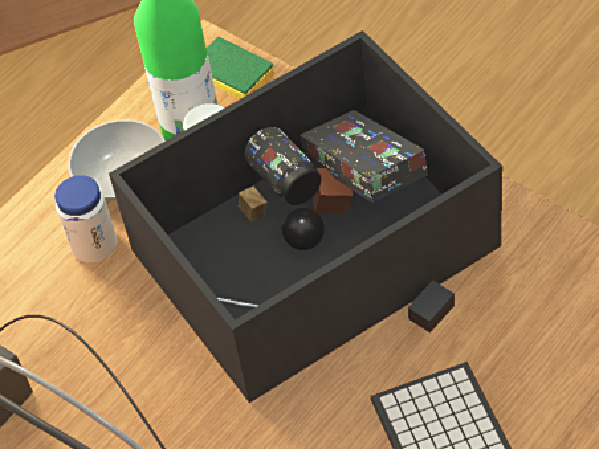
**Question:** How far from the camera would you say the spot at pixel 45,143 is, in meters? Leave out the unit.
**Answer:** 3.2

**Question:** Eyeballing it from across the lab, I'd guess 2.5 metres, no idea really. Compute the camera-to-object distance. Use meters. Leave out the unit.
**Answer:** 3.2

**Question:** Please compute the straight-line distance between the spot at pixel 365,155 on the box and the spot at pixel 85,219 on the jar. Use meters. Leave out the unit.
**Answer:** 0.4

